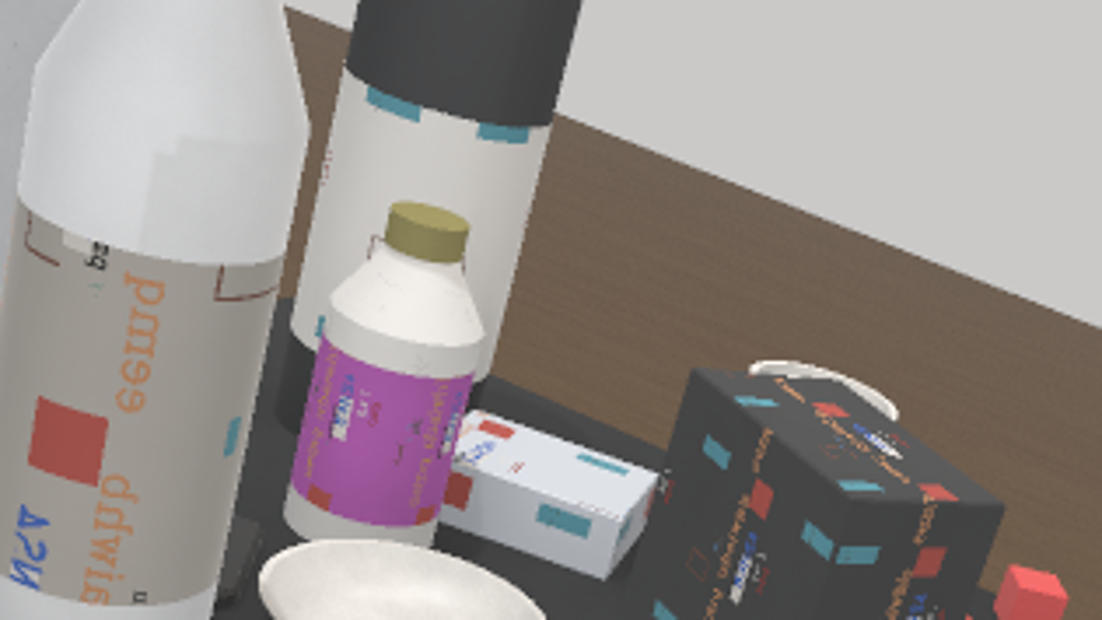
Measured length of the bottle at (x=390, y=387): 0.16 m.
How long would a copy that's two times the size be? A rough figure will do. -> 0.32 m
